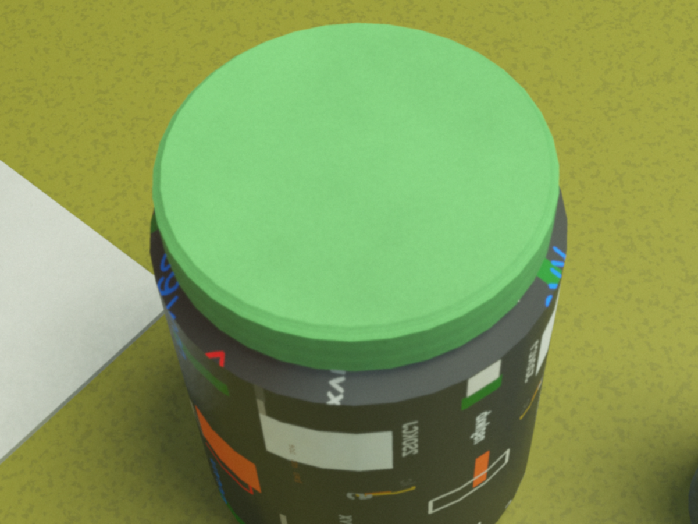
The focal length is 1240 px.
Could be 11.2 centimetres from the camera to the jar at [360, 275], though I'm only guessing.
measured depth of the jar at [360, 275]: 23.4 centimetres
